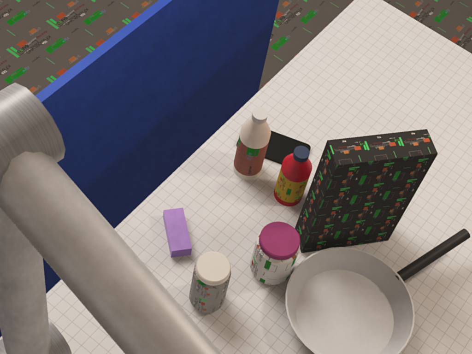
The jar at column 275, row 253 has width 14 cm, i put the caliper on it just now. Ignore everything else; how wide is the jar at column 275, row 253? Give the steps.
True span ≈ 14.0 cm, as given
There's nothing to calculate: the width is 14.0 cm.
